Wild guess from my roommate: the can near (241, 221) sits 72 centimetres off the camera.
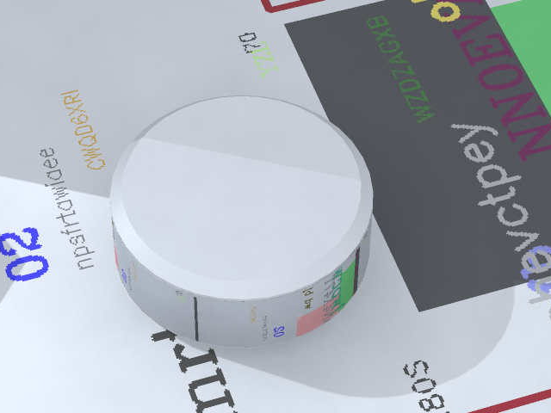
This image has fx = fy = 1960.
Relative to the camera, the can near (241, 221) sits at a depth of 62.2 centimetres.
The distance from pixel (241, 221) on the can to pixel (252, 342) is 3.9 centimetres.
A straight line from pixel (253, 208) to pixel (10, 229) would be 9.1 centimetres long.
